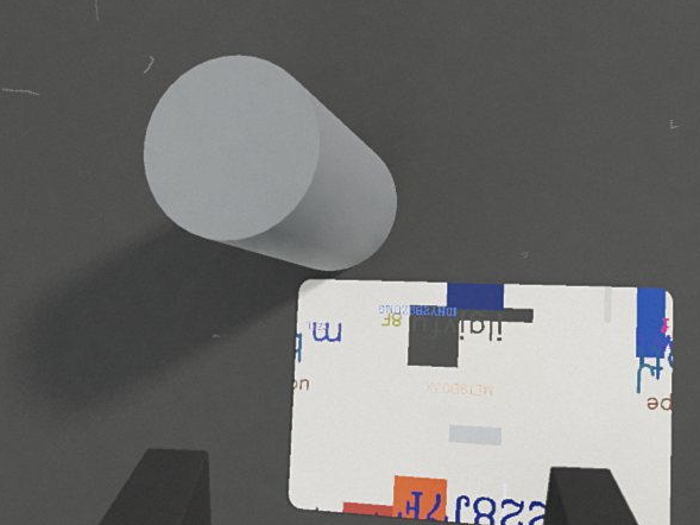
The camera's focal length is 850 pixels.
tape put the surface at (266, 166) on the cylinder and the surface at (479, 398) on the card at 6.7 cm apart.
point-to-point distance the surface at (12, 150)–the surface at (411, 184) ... 9.3 cm
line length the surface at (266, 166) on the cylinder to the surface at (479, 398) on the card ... 6.7 cm
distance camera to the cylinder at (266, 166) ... 12.4 cm
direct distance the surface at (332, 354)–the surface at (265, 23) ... 7.2 cm
